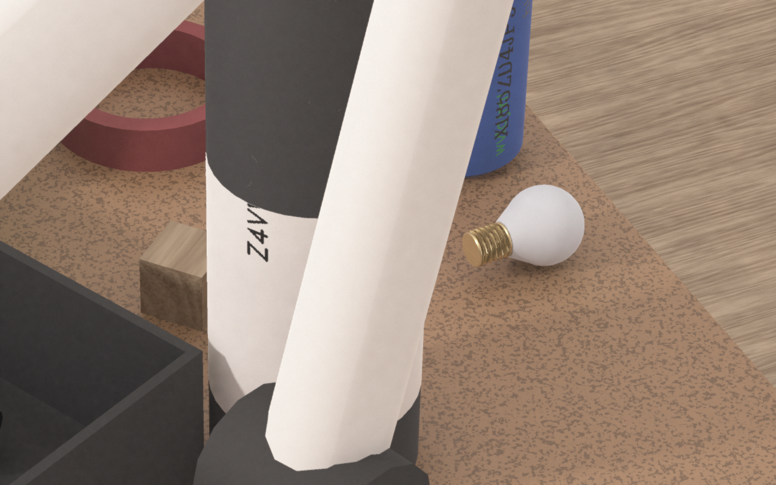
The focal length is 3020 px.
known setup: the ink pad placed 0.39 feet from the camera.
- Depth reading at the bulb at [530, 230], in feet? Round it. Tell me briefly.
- Estimated at 4 feet.
